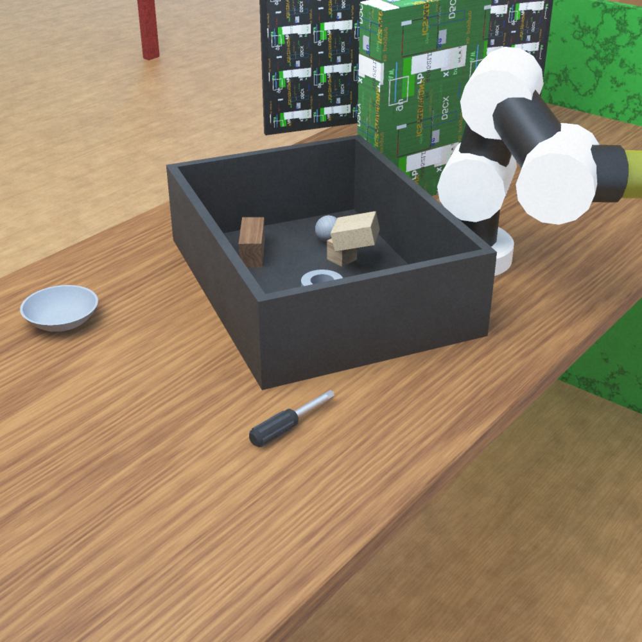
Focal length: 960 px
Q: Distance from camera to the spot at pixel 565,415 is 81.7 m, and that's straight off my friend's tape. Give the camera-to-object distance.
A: About 81.7 inches, going by the photo. Is 81.7 m a typo?
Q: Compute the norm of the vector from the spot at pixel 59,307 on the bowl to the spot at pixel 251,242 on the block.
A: around 10.8 inches
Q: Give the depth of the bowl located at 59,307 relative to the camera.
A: around 49.2 inches
